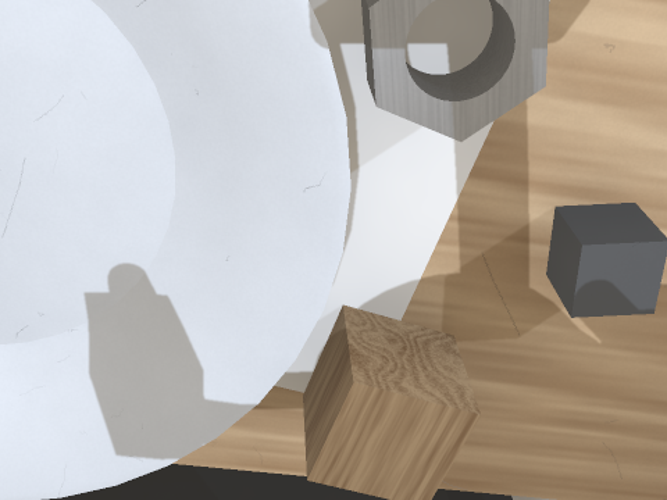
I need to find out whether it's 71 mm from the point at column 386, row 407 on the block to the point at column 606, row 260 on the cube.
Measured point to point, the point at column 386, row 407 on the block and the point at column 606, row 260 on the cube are 67 mm apart.
